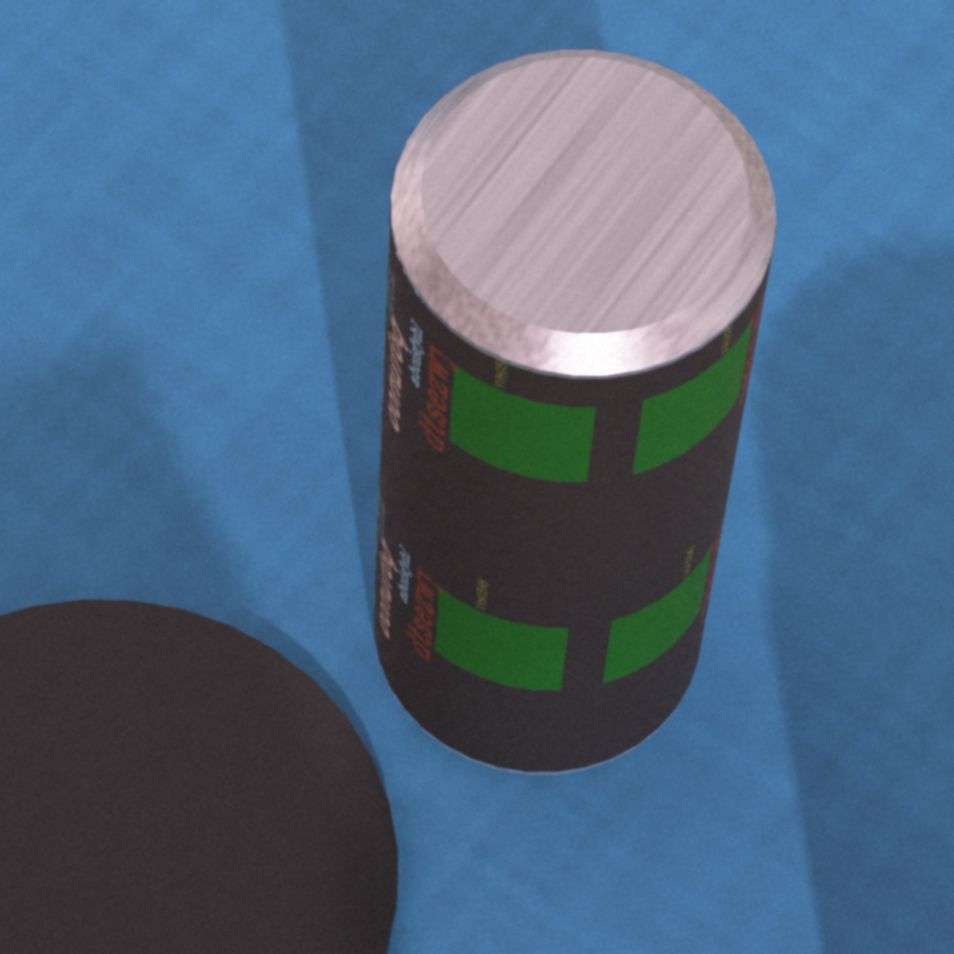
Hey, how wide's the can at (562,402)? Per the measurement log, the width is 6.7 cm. 6.7 cm
